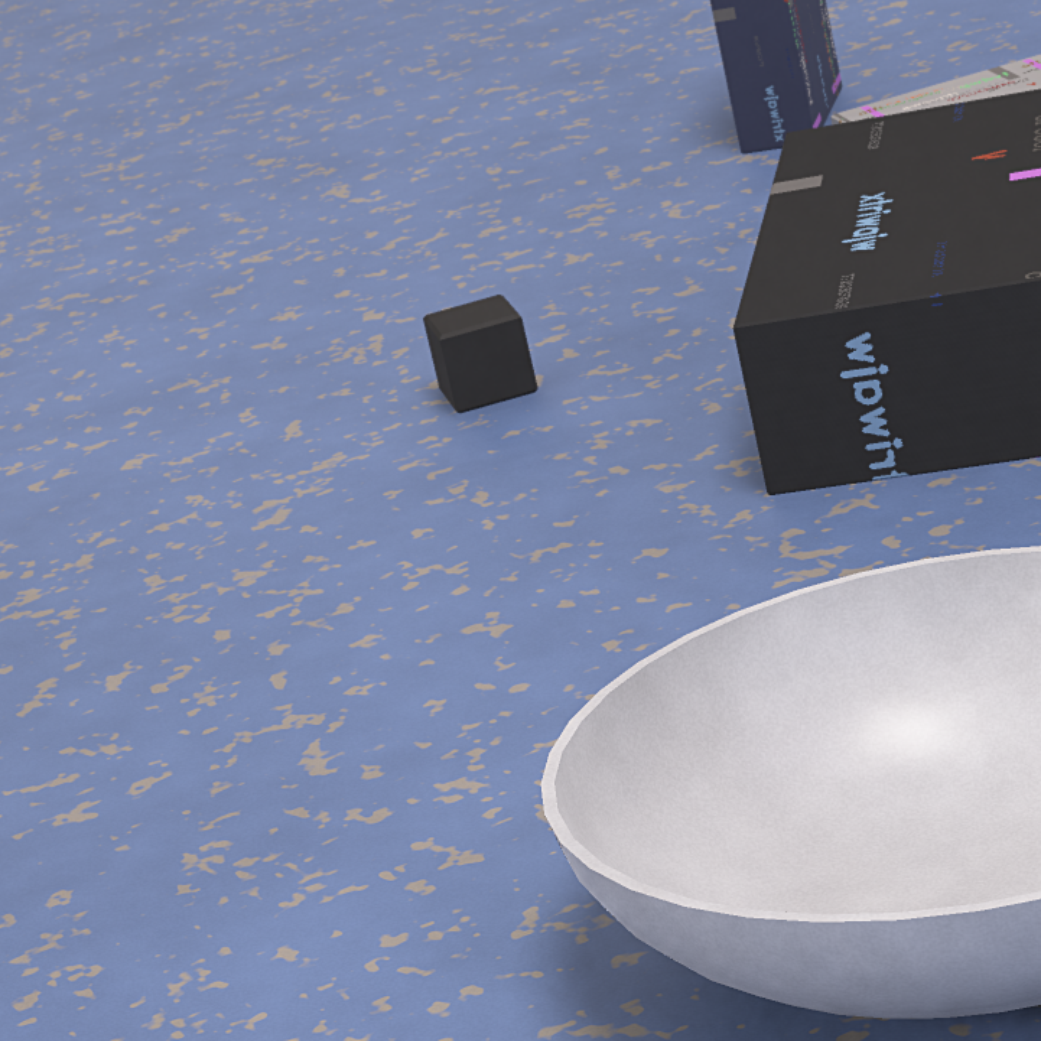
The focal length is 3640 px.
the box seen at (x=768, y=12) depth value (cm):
135.6
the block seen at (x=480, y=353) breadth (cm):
3.1
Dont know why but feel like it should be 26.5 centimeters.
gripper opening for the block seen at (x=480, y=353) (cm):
3.1
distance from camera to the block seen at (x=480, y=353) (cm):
117.8
